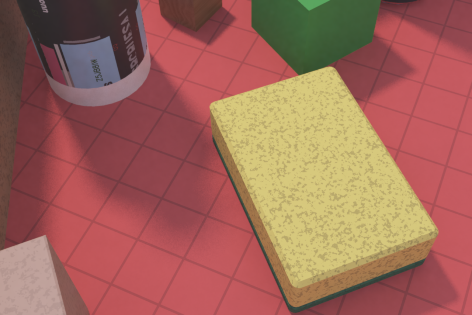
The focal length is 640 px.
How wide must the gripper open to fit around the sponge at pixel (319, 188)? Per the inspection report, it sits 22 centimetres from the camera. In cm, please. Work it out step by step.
Depth = 22.0 cm, as given
Opposite edges: (246, 215), (388, 151)
Span in the image = √((388 - 246)² + (215 - 151)²) = 156 px
Real span = depth · span in the image / focal length = 22.0 · 156 / 640 = 5.4 cm
